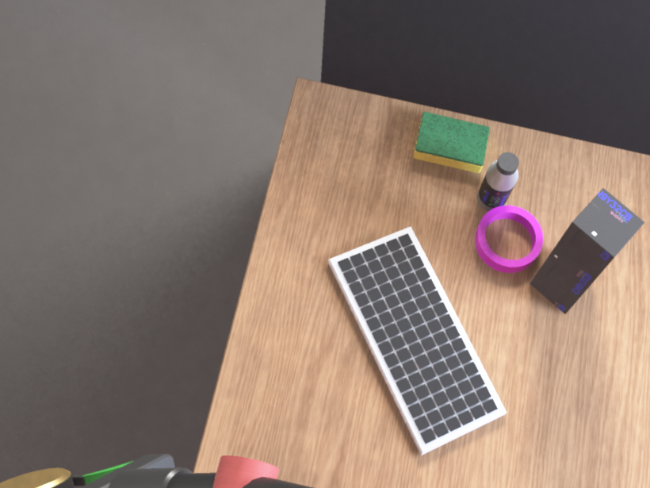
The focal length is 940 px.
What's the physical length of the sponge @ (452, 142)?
about 0.1 m
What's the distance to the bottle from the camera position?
about 1.34 m
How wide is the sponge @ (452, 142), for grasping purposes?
about 0.07 m
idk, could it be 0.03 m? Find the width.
about 0.07 m
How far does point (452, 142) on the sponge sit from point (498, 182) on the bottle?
about 0.12 m
